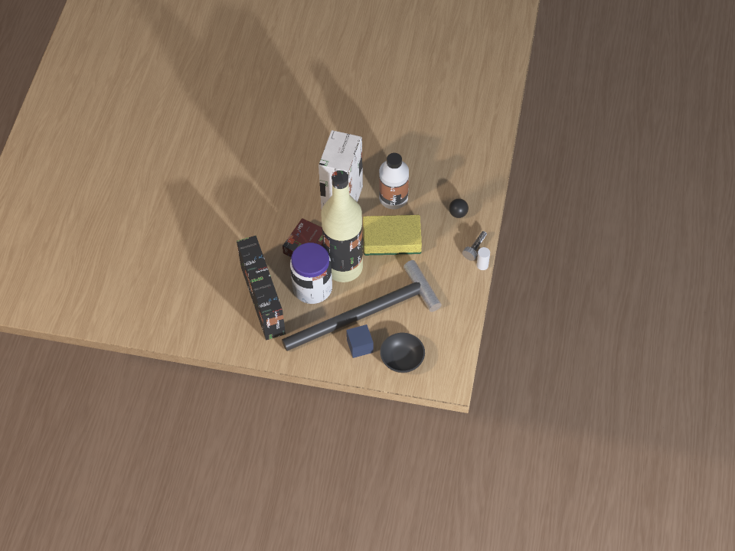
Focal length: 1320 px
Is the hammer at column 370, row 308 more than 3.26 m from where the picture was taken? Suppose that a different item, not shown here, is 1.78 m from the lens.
no
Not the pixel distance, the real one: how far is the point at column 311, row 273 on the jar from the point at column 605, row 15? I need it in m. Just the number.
1.95
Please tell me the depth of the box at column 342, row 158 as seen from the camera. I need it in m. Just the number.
2.54
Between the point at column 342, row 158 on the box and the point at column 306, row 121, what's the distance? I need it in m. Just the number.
0.29
